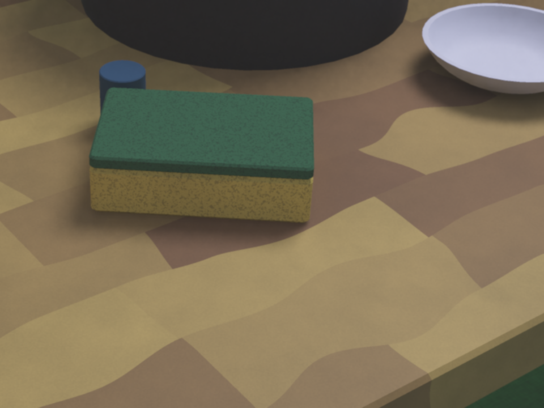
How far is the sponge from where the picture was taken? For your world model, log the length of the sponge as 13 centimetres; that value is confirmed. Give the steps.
Actual size ≈ 13.0 cm, as given
Endpoints: (91, 149), (313, 160)
Apparent size = √((313 − 91)² + (160 − 149)²) = 222 px
Focal length ≈ 1170 px
Distance from the camera = focal length × actual size ÷ apparent size = 1170 × 13.0 ÷ 222 = 68.5 cm
